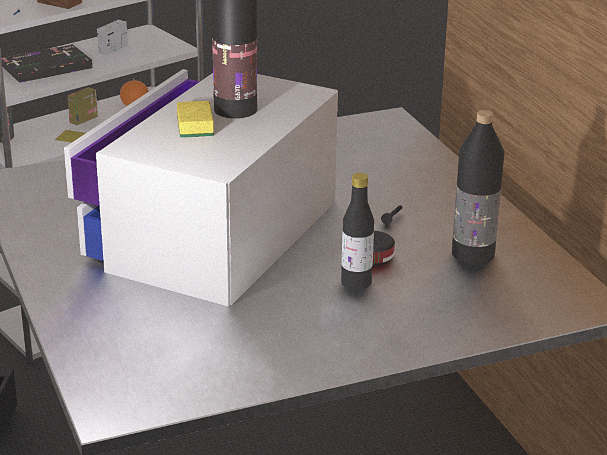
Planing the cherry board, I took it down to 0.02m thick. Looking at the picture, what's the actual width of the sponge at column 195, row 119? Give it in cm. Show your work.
Depth ≈ 254.1 cm
Opposite edges: (178, 119), (212, 118)
Apparent span = sqrt((212 - 178)^2 + (119 - 118)^2) = 34 px
Focal length ≈ 1320 px
Physical span = depth * apparent span / focal length = 254.1 * 34 / 1320 = 6.5 cm
